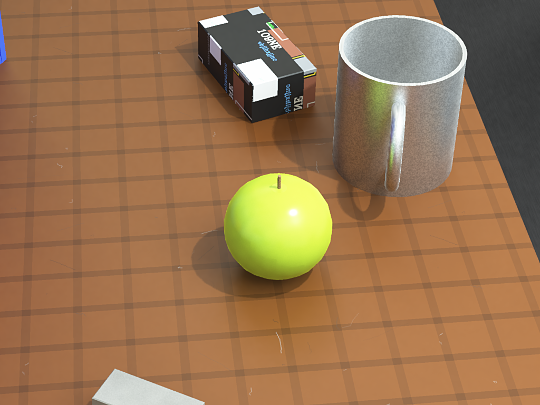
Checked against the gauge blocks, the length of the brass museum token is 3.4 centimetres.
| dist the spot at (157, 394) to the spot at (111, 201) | 22 centimetres. |
